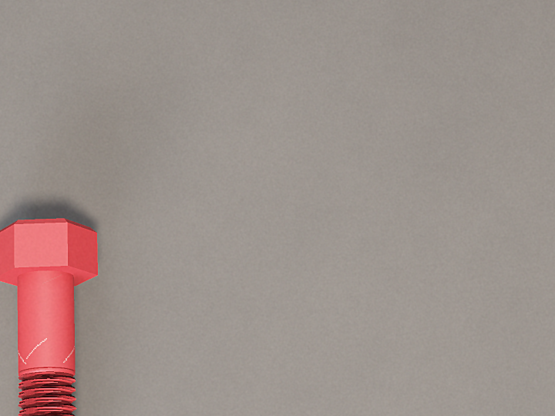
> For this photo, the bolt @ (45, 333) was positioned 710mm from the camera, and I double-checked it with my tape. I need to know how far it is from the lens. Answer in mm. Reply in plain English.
The distance from the camera to the bolt @ (45, 333) is 710 mm.
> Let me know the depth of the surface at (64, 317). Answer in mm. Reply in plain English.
The depth of the surface at (64, 317) is 714 mm.
